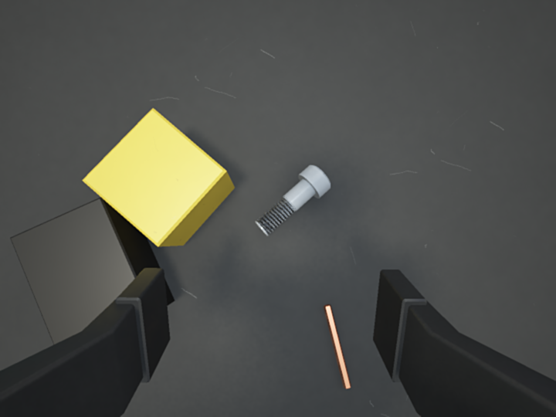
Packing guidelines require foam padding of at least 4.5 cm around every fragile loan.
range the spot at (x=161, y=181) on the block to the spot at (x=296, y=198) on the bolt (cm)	7.3
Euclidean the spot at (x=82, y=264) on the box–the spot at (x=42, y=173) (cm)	8
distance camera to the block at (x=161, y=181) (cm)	13.8
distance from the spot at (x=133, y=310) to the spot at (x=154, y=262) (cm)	10.5
